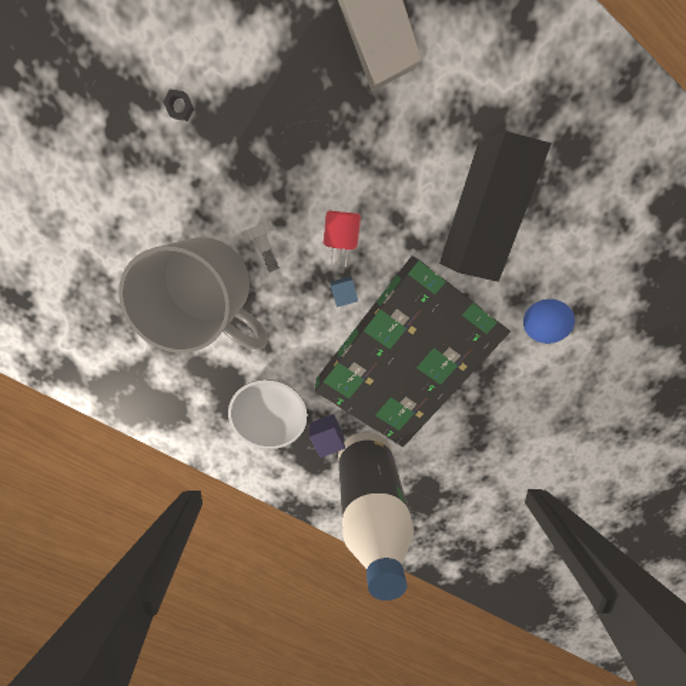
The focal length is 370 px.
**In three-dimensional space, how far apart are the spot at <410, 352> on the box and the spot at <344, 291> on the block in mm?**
86 millimeters

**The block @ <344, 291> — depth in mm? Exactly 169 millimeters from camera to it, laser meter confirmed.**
169 millimeters

